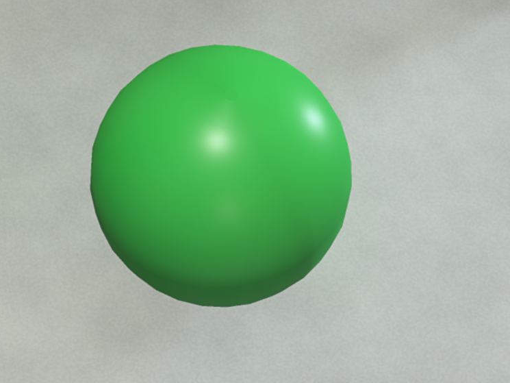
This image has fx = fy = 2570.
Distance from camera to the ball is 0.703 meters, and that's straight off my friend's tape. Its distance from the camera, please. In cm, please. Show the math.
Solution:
Distance from the camera ≈ 70.3 cm (given)
Answer: 70.3 cm
